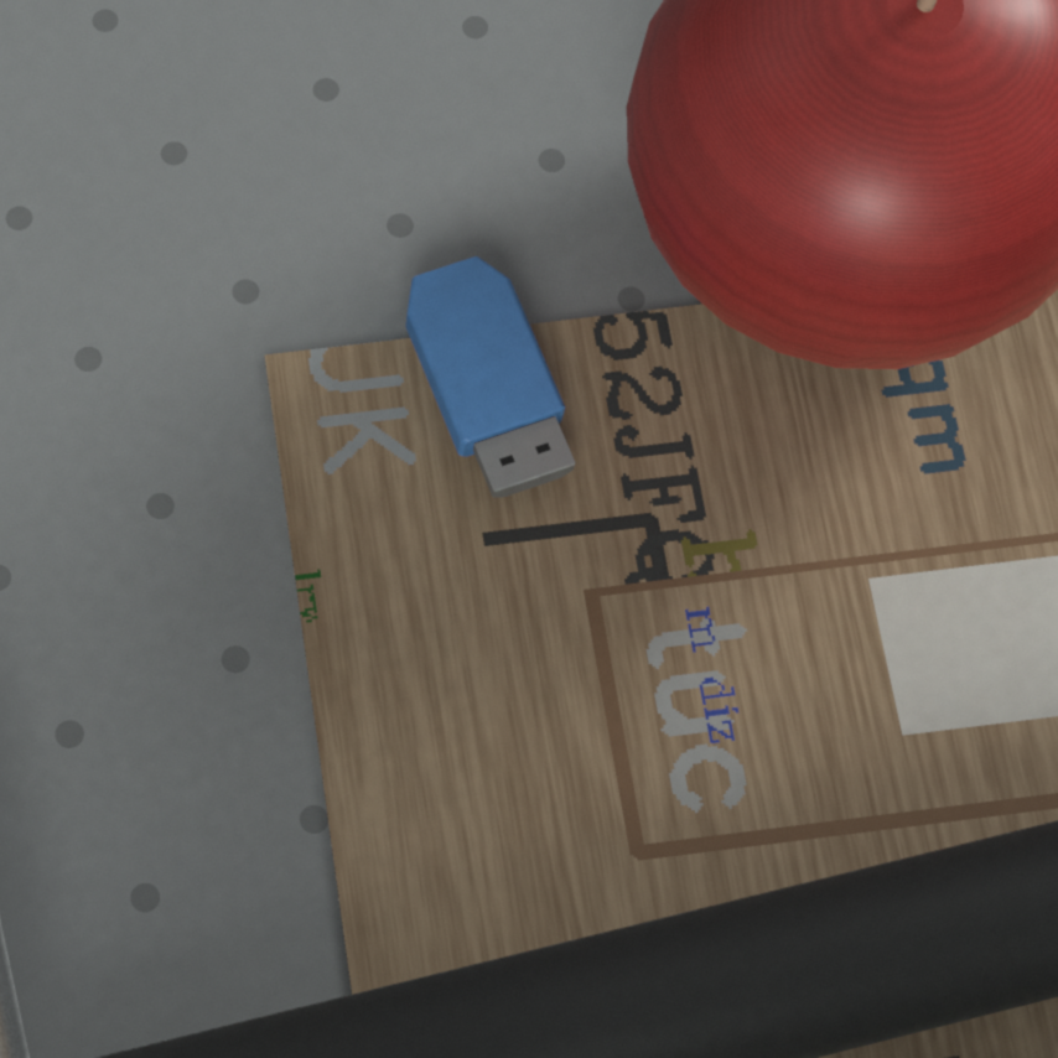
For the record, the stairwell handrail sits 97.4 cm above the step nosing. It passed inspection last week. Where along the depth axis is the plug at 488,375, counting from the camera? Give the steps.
True span: about 4.0 cm
Edge pixels: (444, 267), (535, 486)
Span in pixels = sqrt((535 - 444)^2 + (486 - 267)^2) = 237 px
Focal length: about 2640 px
Distance from the camera = focal length * true span / span in pixels = 2640 * 4.0 / 237 = 44.6 cm
